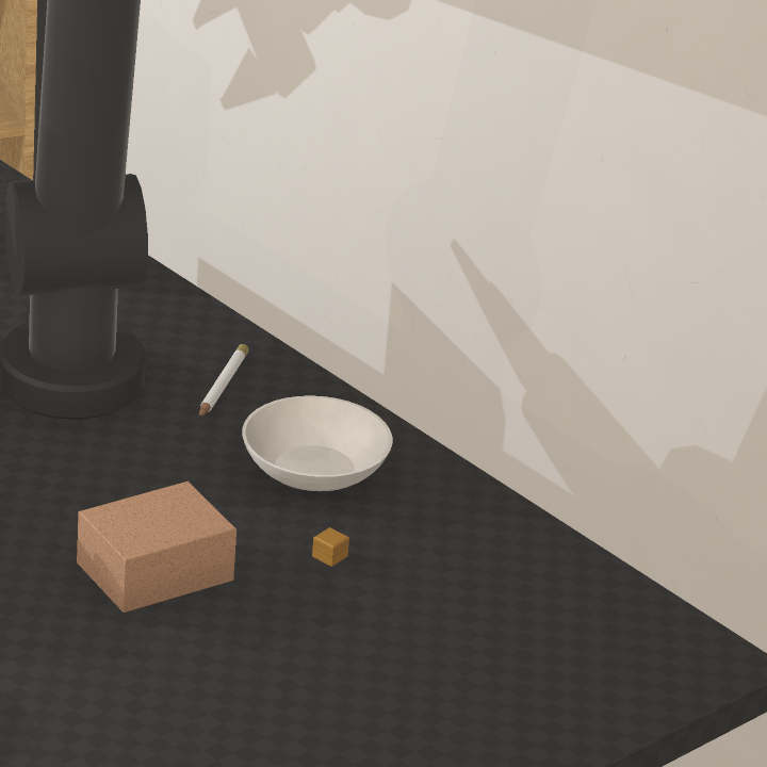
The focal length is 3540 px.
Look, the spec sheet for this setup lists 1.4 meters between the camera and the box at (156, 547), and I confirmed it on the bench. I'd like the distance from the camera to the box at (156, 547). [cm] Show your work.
Depth ≈ 140.0 cm (given)
No estimate is needed, so the answer is 140.0 cm.
